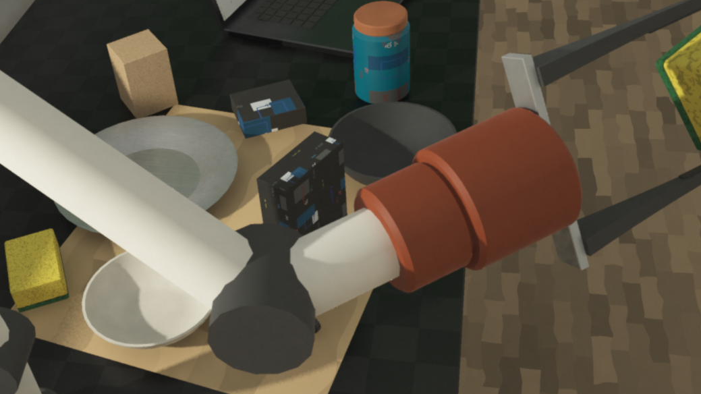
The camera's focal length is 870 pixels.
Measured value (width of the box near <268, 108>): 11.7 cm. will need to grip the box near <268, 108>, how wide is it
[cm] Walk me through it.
Actual span = 11.7 cm (given)
So the width is 11.7 cm.
